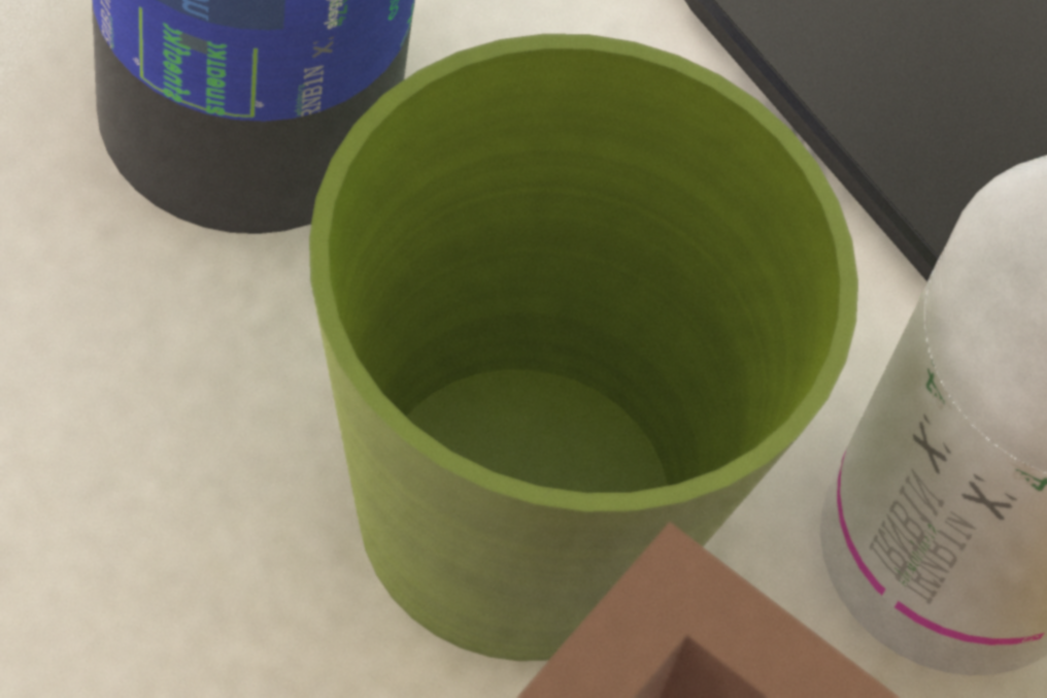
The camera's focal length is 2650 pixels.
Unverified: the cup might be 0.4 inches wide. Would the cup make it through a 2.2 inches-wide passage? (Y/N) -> N
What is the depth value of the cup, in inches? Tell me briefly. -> 19.5 inches.
